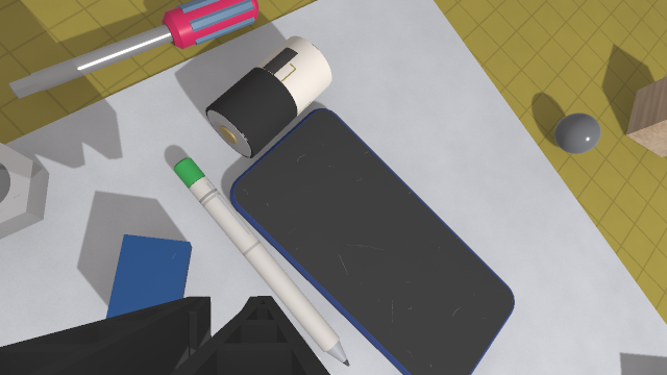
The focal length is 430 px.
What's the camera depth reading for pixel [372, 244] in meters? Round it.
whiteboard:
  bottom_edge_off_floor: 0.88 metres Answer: 0.23 metres
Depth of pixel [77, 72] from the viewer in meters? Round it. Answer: 0.21 metres
